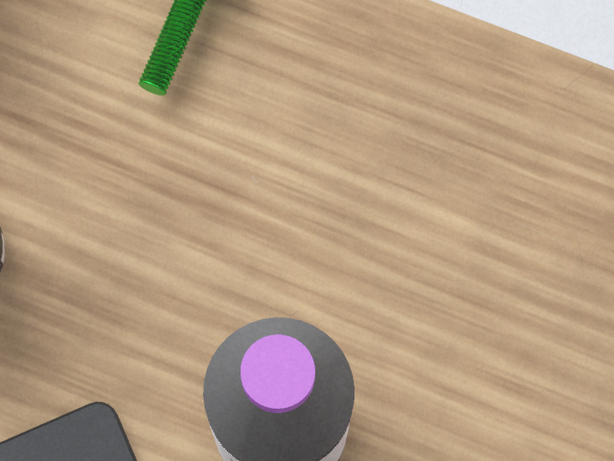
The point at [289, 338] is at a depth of 0.735 meters.
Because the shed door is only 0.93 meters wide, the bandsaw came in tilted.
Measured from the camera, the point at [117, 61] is 0.958 meters away.
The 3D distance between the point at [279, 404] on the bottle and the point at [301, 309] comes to 0.201 meters.
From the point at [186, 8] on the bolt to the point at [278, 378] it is 0.274 meters.
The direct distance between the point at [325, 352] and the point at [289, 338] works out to 0.045 meters.
